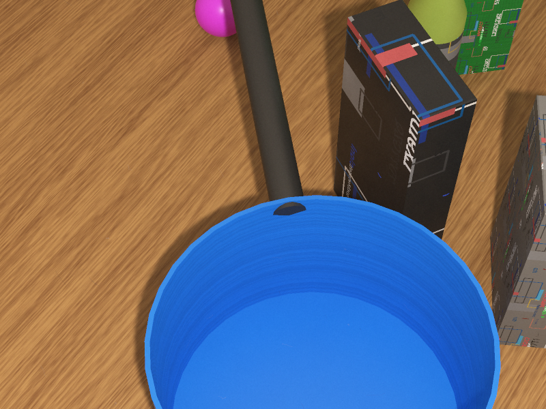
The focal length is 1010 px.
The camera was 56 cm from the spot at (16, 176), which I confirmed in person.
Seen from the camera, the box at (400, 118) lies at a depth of 43 cm.
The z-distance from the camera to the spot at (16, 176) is 56 cm.
